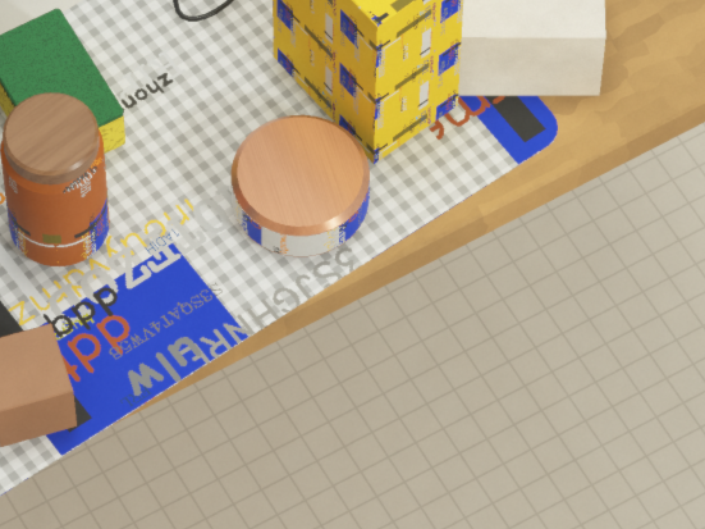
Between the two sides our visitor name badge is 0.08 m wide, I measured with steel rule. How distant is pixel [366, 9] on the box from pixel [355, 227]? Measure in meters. About 0.16 m.
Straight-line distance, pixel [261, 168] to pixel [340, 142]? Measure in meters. Looks like 0.05 m.
